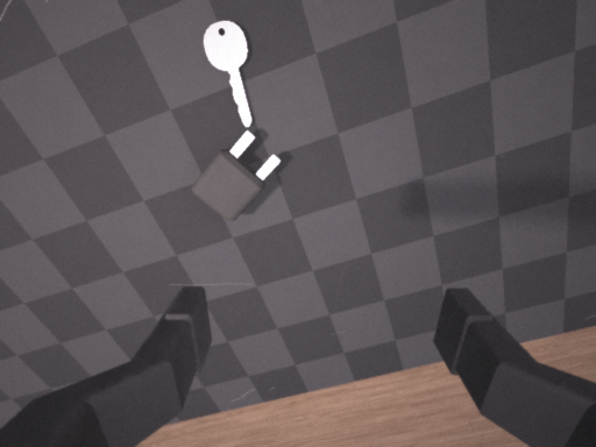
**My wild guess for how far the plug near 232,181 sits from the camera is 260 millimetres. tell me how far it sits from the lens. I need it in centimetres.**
19.8 cm

